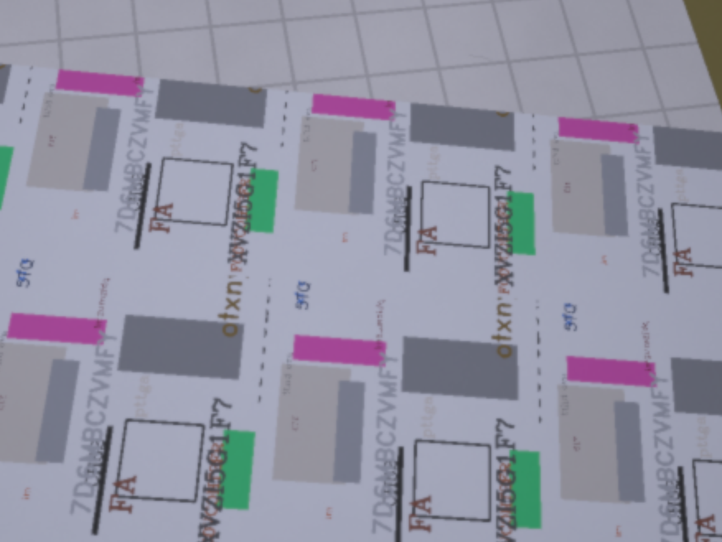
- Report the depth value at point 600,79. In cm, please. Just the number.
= 24.2
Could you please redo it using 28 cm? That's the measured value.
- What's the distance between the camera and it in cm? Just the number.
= 28
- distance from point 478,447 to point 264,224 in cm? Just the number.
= 10
